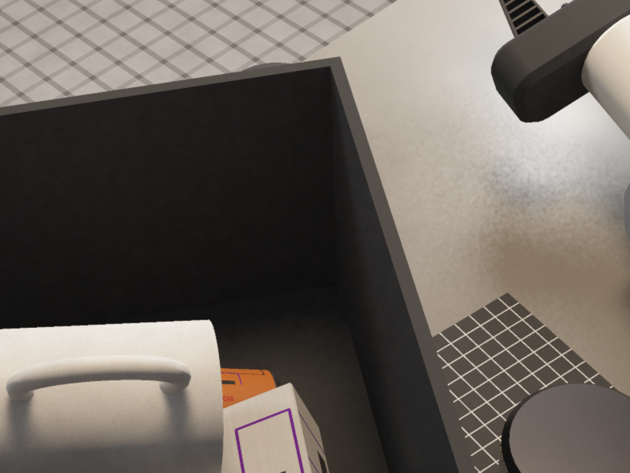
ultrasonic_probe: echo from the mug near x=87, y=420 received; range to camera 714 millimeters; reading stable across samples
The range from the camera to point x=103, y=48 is 2888 millimeters.
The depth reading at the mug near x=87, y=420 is 714 millimeters.
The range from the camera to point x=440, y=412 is 688 millimeters.
